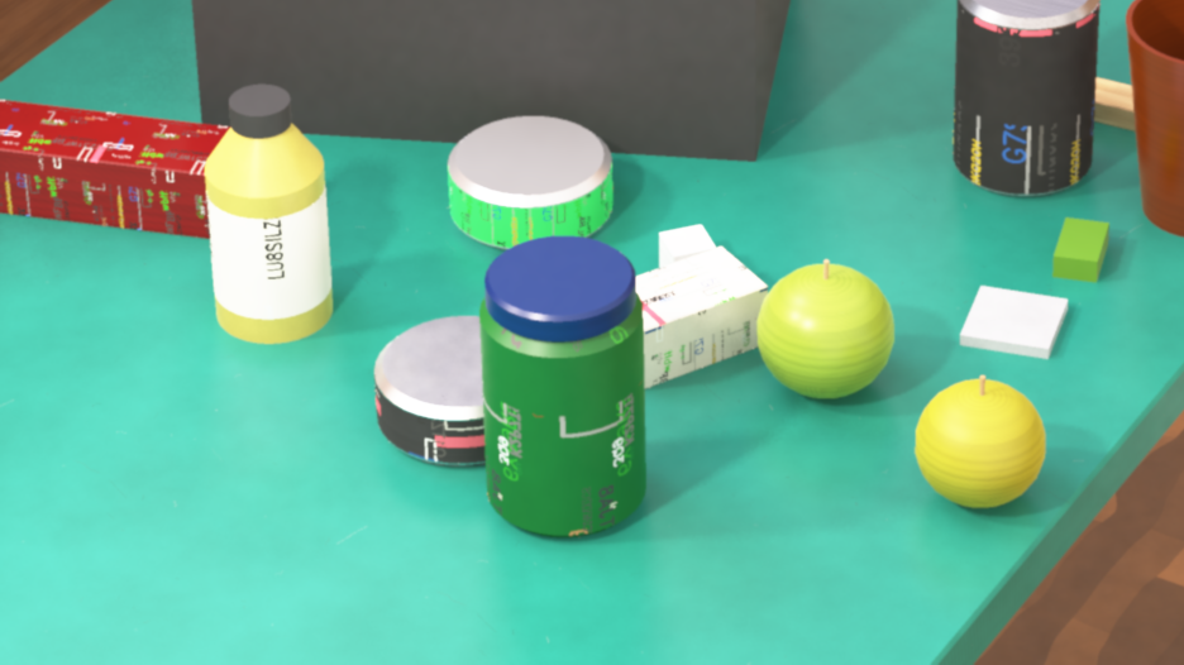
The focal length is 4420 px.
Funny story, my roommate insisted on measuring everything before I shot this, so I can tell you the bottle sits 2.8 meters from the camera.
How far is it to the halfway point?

1.4 meters

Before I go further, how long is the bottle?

0.17 meters

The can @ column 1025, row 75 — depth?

2.94 meters

